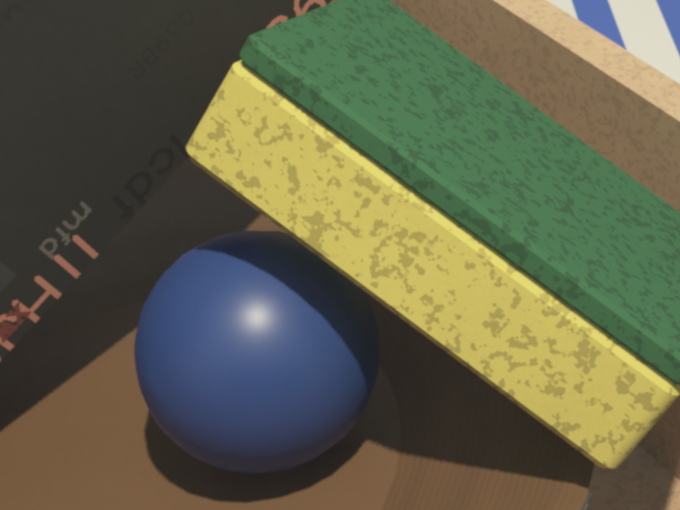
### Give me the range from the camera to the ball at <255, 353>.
29.4 centimeters

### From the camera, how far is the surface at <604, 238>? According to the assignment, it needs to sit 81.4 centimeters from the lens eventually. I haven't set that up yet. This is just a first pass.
28.5 centimeters

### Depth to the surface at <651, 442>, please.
40 centimeters

